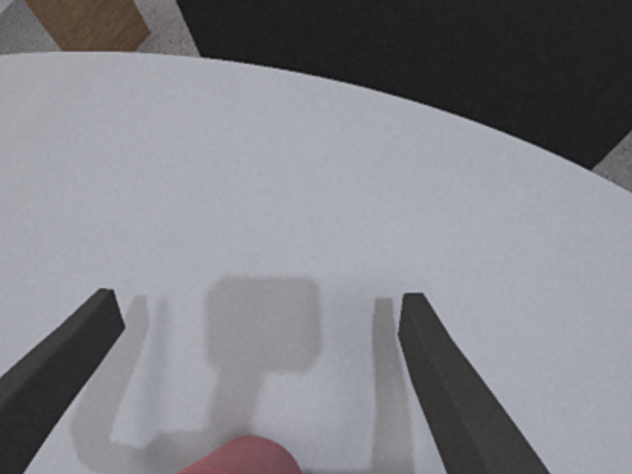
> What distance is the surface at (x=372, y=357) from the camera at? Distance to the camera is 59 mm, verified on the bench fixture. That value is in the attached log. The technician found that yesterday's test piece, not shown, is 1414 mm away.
59 mm
